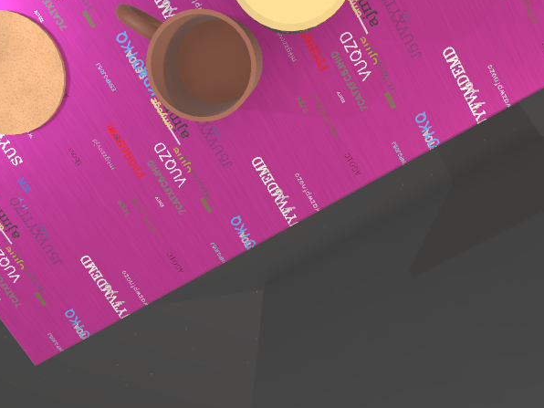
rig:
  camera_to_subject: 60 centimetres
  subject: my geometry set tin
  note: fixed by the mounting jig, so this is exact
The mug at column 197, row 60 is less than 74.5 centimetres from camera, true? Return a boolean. True
